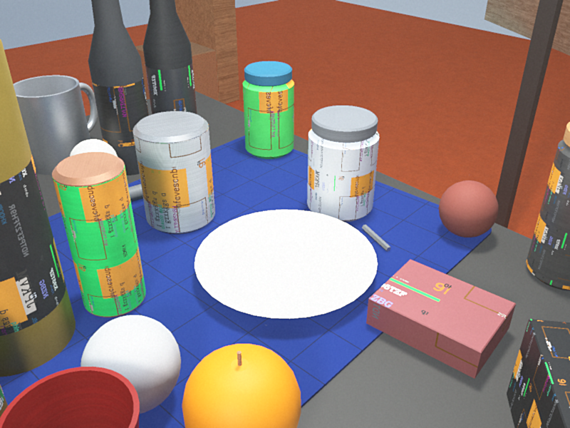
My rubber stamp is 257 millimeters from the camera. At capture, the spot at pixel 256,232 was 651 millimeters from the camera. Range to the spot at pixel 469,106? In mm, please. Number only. 3881
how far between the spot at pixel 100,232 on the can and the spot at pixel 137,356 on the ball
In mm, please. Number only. 130
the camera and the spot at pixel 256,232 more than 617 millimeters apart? yes
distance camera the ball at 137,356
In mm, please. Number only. 411
